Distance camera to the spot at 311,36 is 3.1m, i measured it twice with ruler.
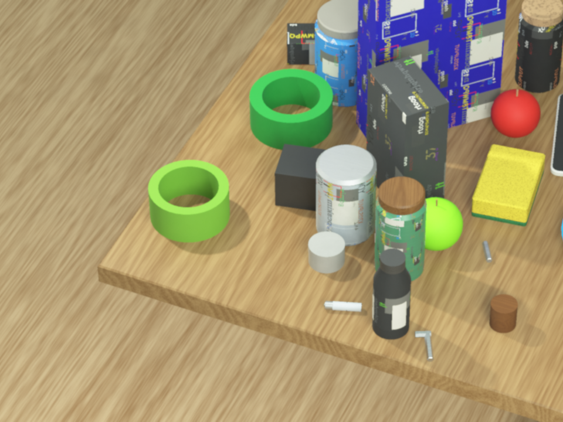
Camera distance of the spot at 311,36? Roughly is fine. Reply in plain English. The spot at 311,36 is at a depth of 3.1m.
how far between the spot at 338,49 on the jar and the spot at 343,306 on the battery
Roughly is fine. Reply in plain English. The distance from the spot at 338,49 on the jar to the spot at 343,306 on the battery is 0.4m.
